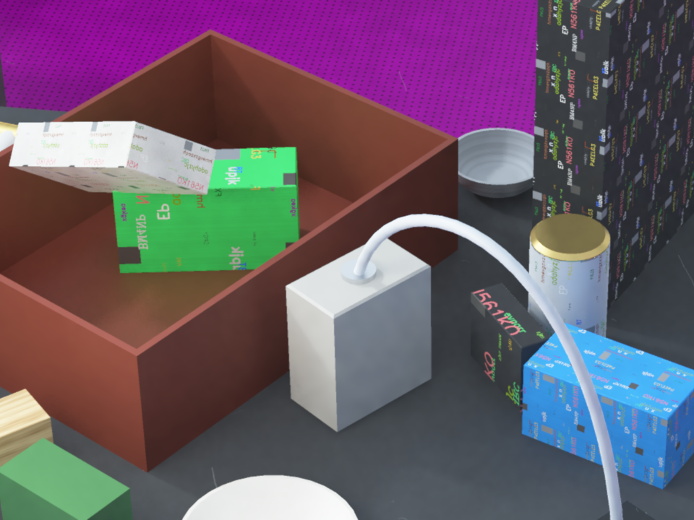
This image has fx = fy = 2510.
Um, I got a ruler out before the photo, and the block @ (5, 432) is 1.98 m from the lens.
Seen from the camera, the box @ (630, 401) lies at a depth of 1.98 m.
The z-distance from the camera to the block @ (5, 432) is 1.98 m.
